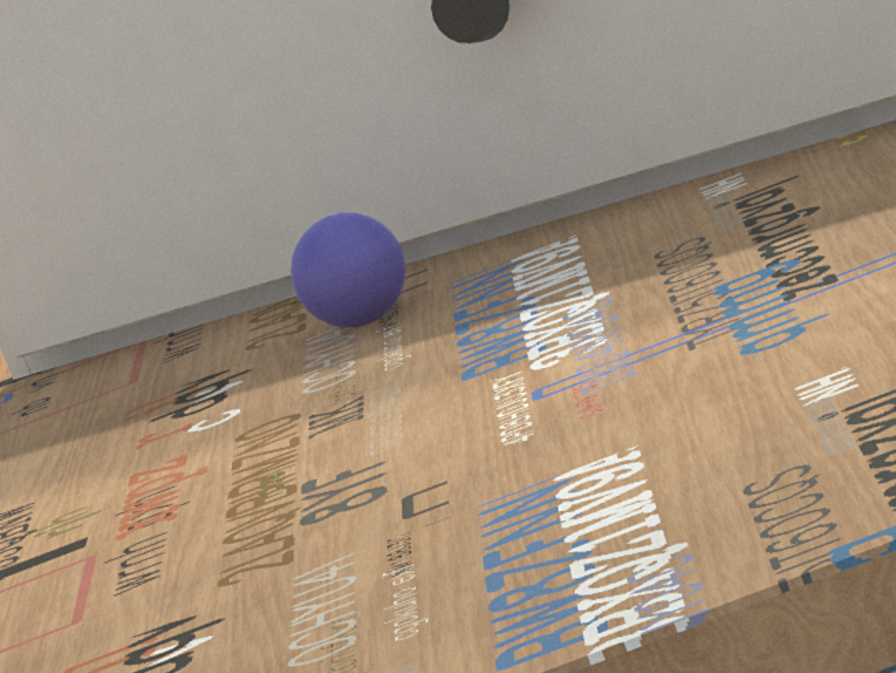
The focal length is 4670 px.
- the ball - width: 0.04 m.
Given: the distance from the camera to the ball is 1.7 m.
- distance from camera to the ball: 1.7 m.
